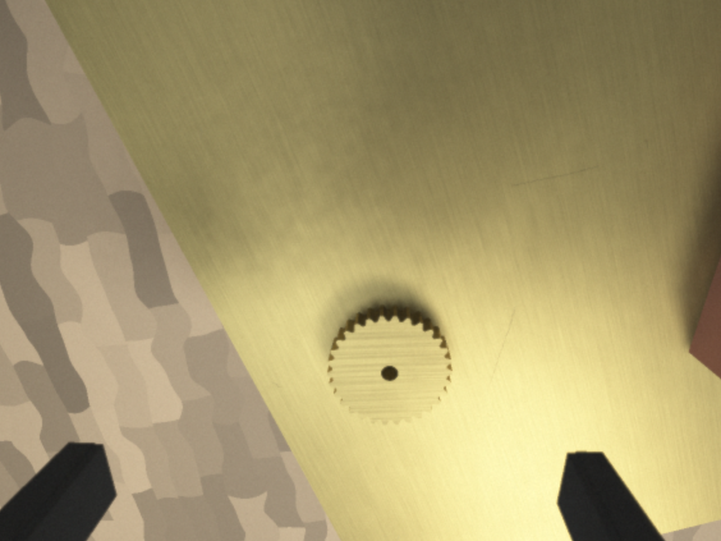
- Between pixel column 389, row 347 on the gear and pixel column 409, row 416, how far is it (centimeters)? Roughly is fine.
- About 3 centimeters.
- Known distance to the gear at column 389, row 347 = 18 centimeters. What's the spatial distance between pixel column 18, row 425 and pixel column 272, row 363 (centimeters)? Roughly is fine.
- Straight line: 12 centimeters.
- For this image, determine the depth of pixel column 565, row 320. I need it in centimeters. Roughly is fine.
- That's 18 centimeters.
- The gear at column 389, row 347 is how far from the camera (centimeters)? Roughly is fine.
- 18 centimeters from the camera.
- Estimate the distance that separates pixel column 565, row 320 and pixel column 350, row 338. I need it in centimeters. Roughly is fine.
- It comes to 8 centimeters.
